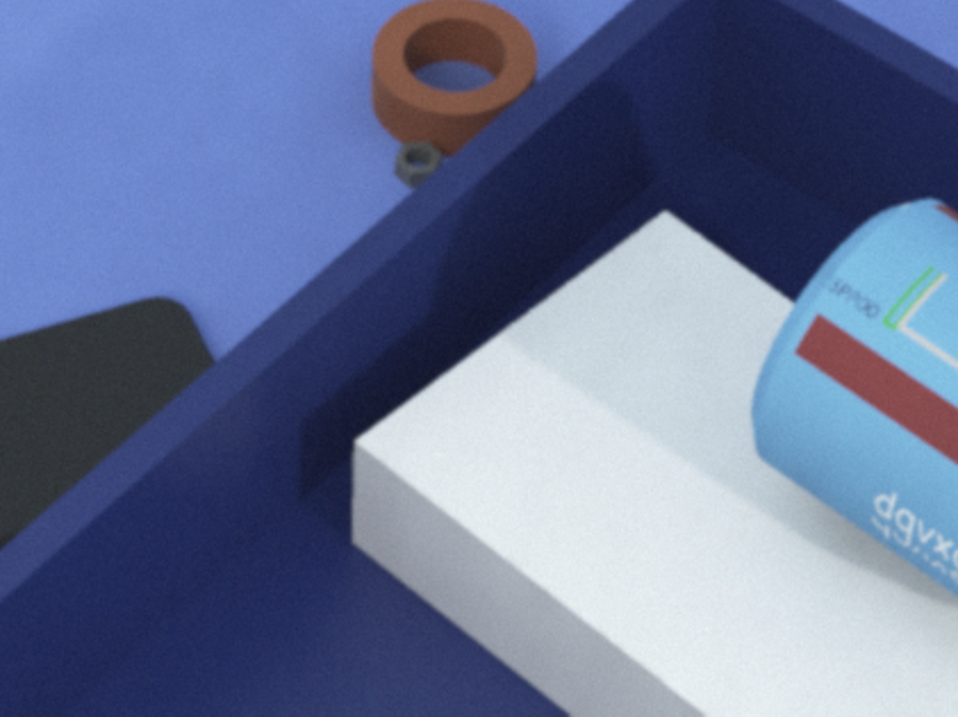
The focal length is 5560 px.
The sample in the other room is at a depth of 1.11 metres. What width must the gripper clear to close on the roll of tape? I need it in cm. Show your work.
Distance from the camera ≈ 171.5 cm
Edge pixels: (380, 123), (507, 12)
Size in the image = sqrt((507 - 380)^2 + (123 - 12)^2) = 169 px
True size = distance from the camera * size in the image / focal length = 171.5 * 169 / 5560 = 5.2 cm
